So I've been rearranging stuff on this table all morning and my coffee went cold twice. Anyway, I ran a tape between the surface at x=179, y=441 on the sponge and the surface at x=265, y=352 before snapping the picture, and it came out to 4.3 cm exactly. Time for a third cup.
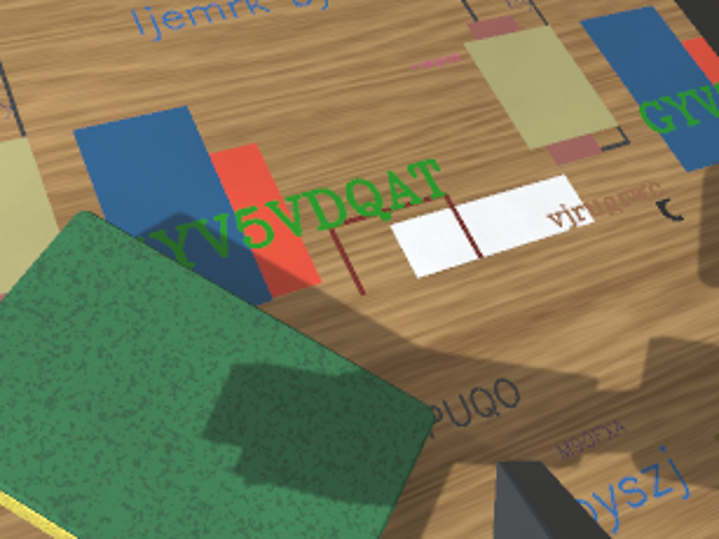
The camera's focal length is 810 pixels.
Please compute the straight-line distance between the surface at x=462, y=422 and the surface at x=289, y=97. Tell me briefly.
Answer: 17.3 cm
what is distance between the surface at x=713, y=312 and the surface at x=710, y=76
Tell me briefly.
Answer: Straight line: 15.3 cm.
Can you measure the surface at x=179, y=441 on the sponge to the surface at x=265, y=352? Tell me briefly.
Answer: Straight line: 4.3 cm.
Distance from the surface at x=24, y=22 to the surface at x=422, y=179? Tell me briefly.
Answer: It comes to 20.1 cm.
